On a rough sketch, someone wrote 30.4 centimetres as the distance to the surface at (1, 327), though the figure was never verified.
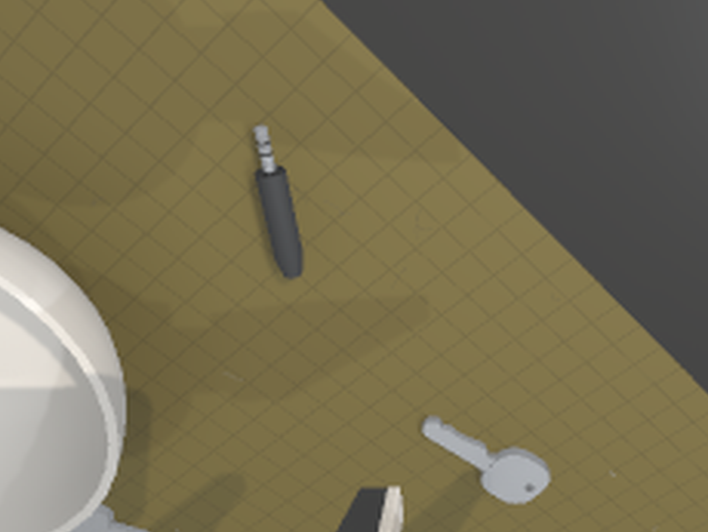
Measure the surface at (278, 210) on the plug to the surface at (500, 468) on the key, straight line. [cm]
about 12.9 cm

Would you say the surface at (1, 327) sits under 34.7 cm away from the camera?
yes

